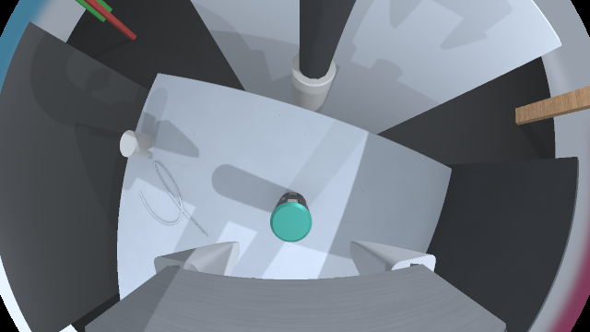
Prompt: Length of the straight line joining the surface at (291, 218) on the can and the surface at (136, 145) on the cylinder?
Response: 34.4 cm

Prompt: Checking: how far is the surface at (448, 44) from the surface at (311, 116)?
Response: 34.4 cm

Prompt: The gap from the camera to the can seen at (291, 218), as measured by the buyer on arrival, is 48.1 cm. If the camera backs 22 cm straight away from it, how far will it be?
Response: 70.1 cm

